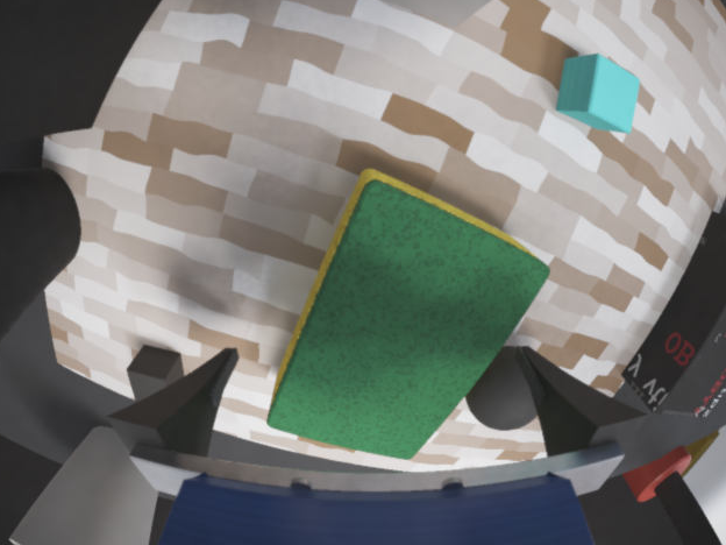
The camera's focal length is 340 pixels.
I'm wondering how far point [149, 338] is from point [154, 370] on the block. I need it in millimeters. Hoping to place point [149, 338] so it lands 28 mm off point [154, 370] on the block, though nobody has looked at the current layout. 20
